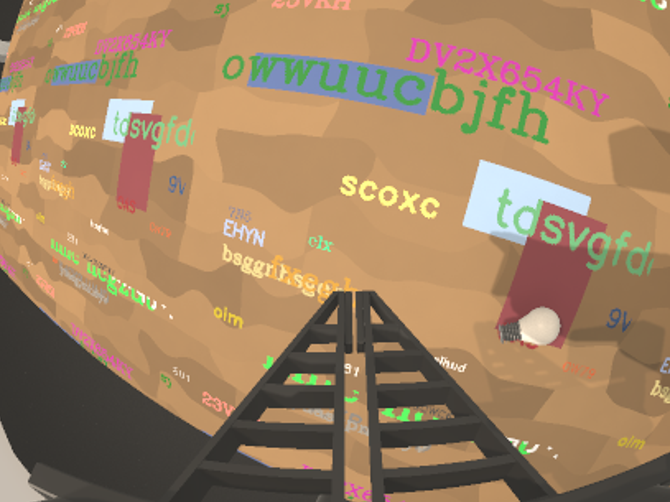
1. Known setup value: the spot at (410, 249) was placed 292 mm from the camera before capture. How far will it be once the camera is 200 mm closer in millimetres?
92
